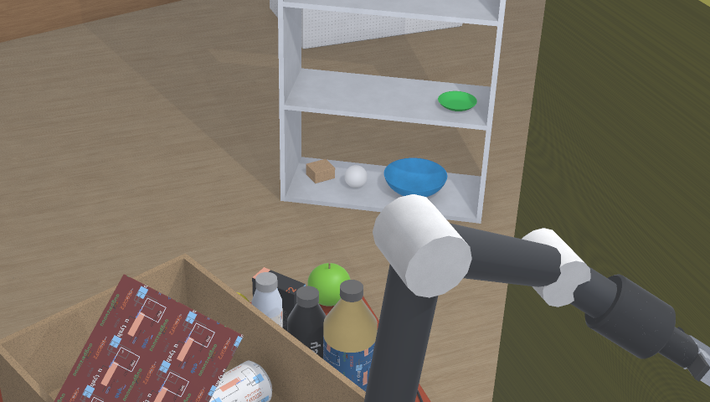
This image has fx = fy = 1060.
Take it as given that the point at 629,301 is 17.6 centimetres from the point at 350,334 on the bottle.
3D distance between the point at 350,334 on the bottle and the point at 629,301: 17.6 centimetres
